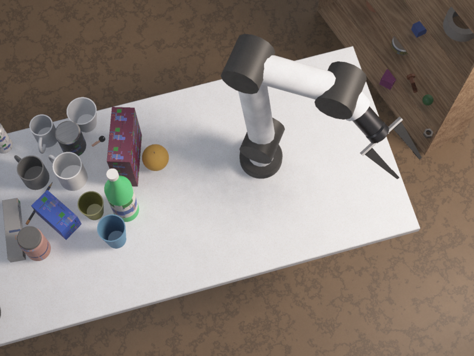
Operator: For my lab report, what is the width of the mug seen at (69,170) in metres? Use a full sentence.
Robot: The mug seen at (69,170) has a width of 0.08 metres.
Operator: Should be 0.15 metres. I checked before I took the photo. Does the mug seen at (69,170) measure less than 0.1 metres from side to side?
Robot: No
